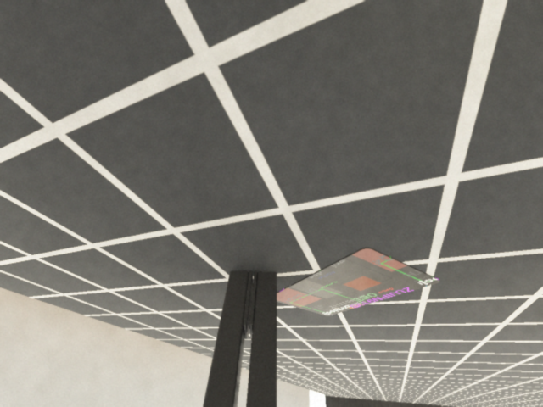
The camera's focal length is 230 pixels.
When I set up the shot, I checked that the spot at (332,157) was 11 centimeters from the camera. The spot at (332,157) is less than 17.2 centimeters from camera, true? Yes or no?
Yes

